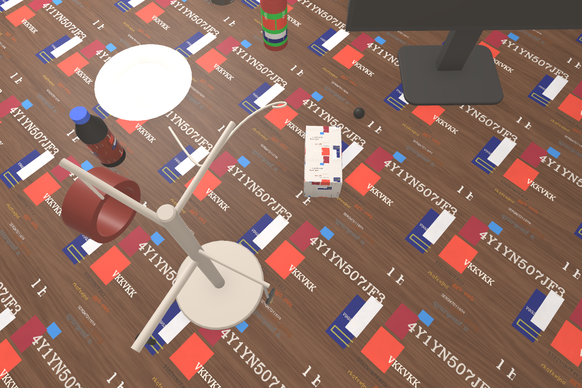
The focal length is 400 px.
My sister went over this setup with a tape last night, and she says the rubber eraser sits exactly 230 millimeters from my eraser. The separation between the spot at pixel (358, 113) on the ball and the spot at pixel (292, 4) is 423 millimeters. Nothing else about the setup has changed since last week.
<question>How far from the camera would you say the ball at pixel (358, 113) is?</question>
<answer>approx. 959 millimeters</answer>
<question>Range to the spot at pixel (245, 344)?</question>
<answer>approx. 769 millimeters</answer>
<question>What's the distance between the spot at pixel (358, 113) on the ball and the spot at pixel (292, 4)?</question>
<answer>423 millimeters</answer>
